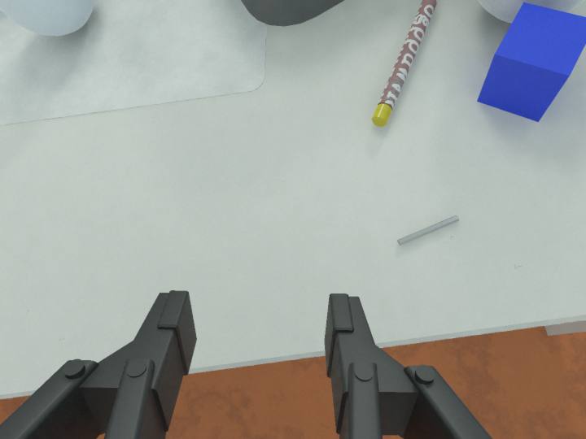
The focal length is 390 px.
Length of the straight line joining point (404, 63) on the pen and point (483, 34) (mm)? 51 mm
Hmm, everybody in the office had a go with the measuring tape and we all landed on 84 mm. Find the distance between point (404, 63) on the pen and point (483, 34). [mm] 84 mm
